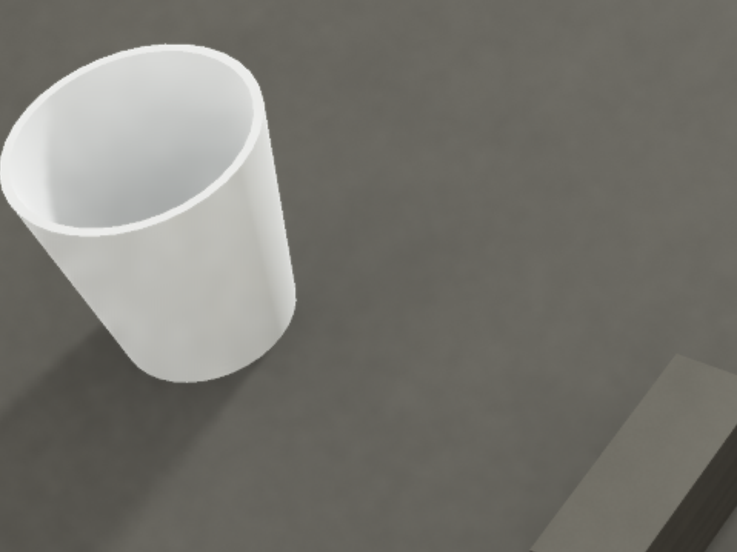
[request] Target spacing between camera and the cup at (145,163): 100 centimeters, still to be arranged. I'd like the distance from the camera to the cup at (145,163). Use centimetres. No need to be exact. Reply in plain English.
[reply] The camera is 82 centimeters from the cup at (145,163).
